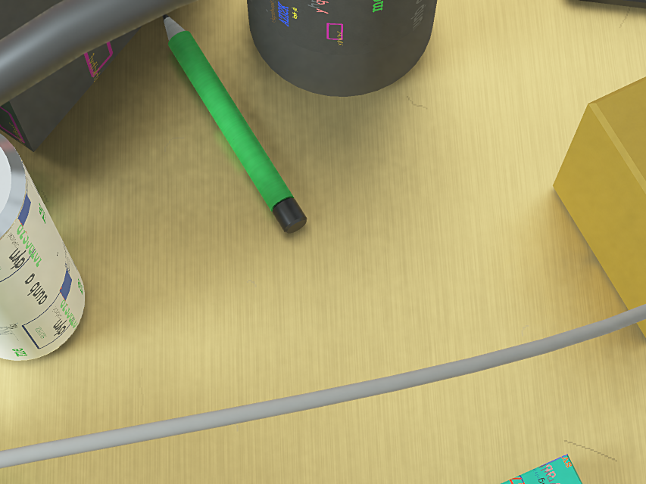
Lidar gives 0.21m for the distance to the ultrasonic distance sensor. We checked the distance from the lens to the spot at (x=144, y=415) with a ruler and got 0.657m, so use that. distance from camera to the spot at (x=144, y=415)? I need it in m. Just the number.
0.657
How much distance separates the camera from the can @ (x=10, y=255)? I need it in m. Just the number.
0.546
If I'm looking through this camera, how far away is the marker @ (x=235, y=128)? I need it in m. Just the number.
0.697
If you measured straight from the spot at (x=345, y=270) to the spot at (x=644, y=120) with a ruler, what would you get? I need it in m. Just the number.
0.172
